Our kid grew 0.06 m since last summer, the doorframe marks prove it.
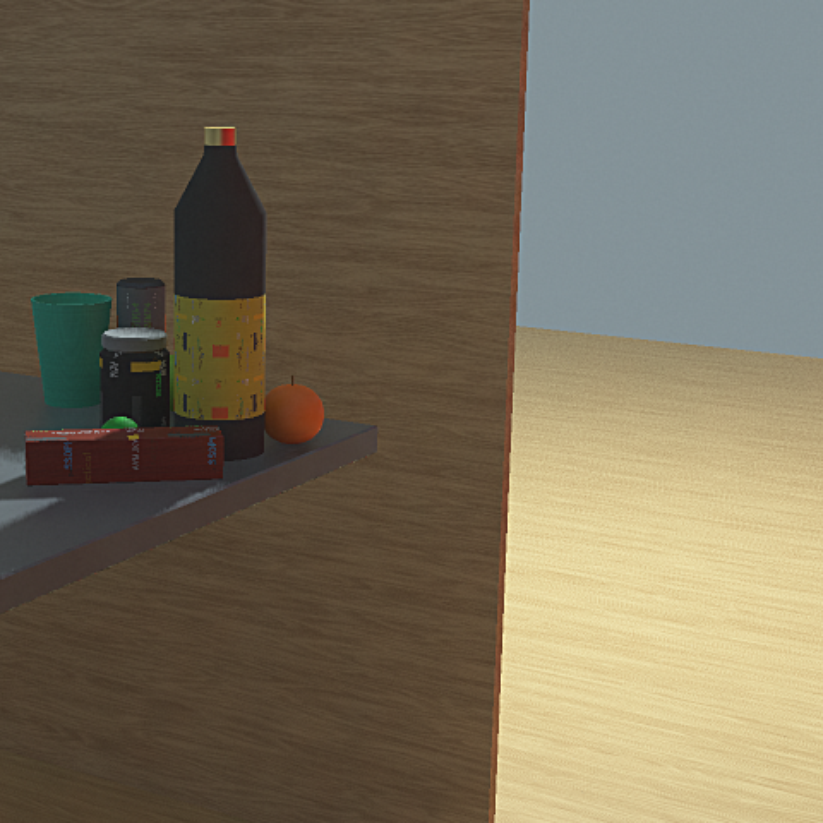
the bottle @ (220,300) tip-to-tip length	0.28 m
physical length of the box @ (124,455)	0.18 m
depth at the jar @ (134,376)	1.65 m
